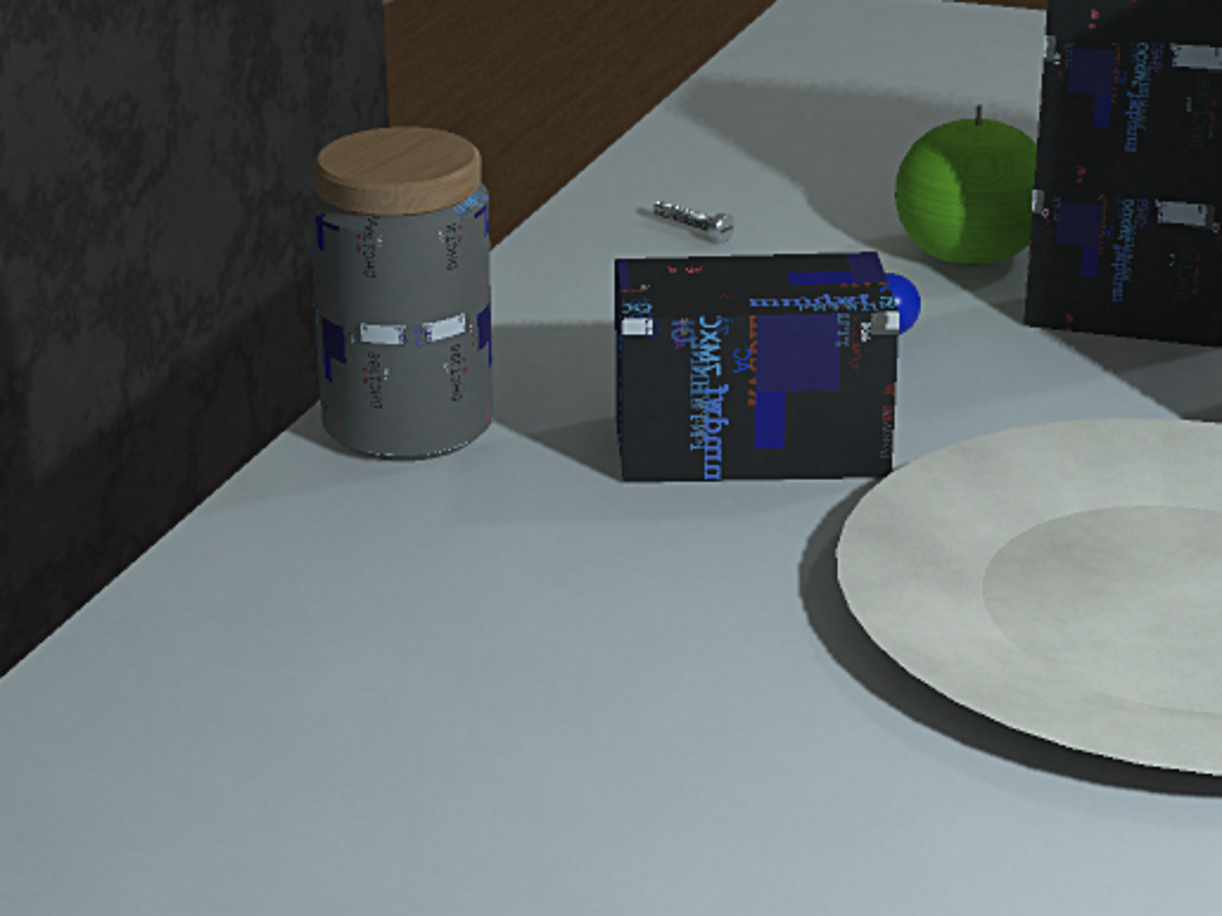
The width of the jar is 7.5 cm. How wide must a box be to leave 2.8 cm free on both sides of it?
13.1 cm

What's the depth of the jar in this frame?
109 cm

